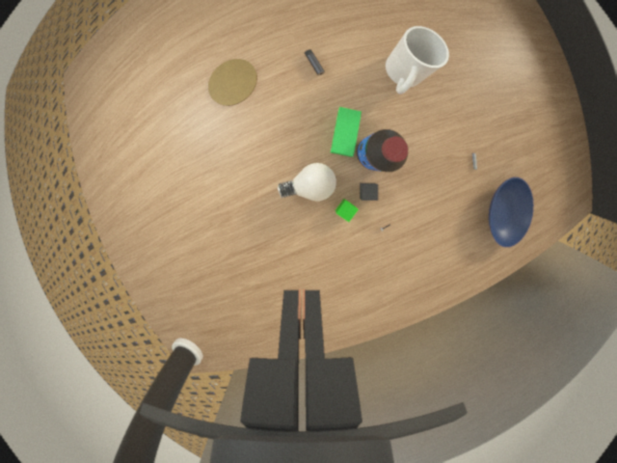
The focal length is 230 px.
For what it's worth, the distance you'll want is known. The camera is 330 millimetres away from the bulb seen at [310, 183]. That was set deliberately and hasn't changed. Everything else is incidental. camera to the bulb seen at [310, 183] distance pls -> 330 millimetres
